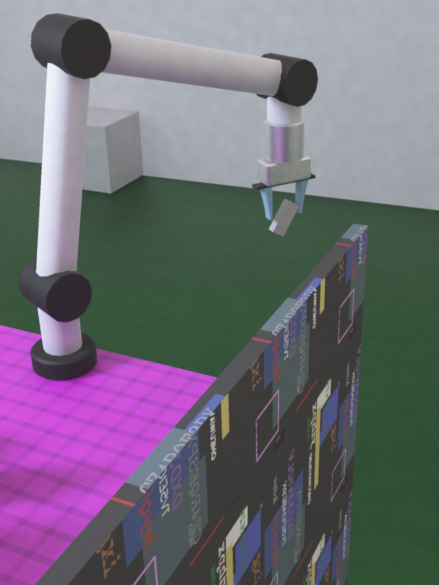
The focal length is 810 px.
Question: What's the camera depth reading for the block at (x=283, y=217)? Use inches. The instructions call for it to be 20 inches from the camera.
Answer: About 59.7 inches.

